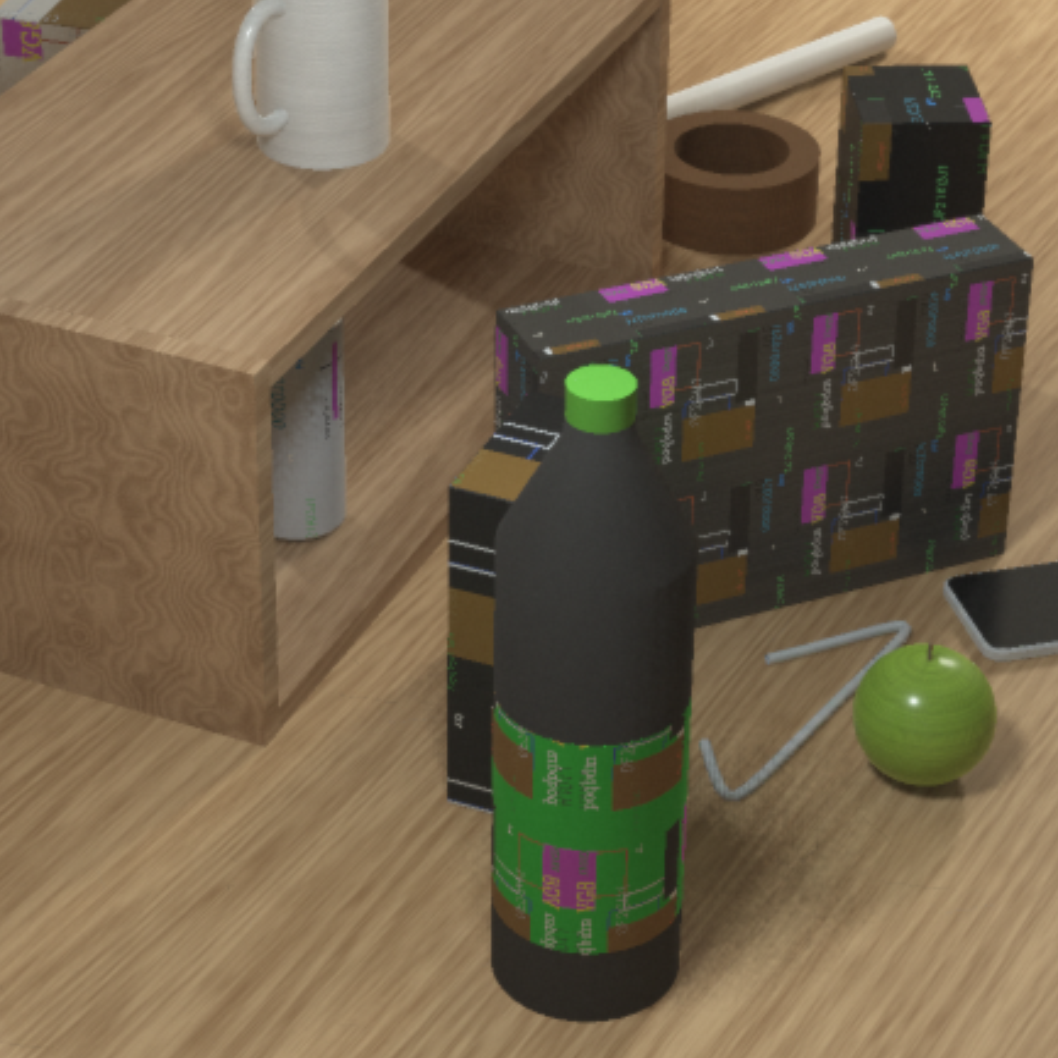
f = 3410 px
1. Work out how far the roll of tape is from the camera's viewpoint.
2.18 m.
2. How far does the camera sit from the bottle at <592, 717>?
1.47 m.
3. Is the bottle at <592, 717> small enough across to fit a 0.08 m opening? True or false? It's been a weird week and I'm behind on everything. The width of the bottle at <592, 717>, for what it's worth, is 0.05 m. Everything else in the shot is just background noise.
True.
